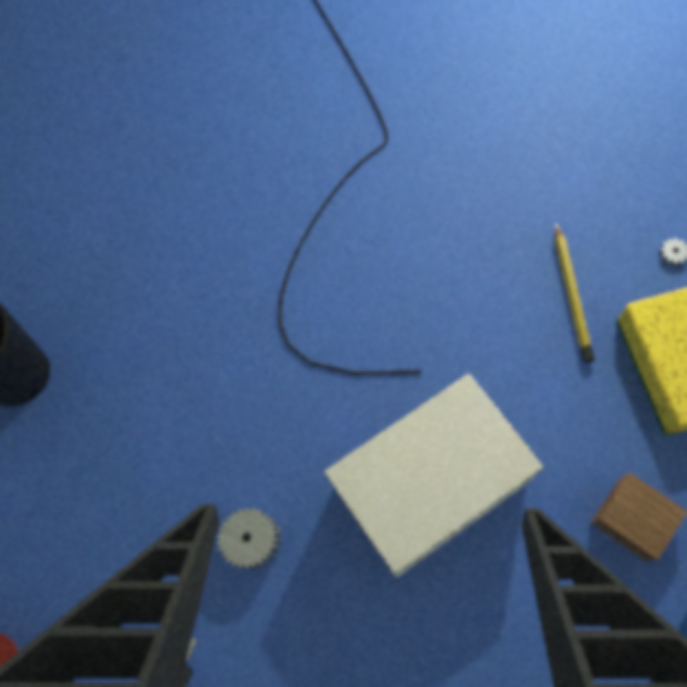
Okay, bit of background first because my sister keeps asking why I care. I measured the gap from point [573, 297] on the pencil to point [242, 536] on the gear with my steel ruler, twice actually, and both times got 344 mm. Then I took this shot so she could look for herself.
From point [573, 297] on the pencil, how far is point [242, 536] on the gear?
344 mm
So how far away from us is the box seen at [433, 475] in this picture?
approximately 403 mm
